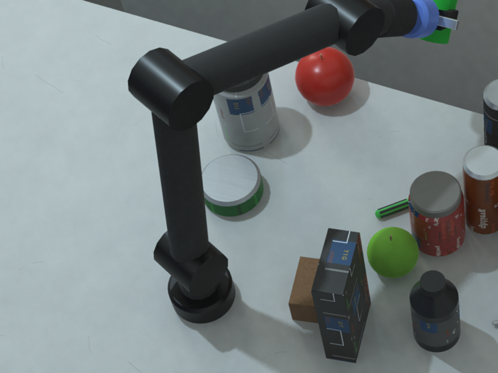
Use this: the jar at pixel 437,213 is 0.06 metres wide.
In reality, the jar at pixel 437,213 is 0.06 metres wide.
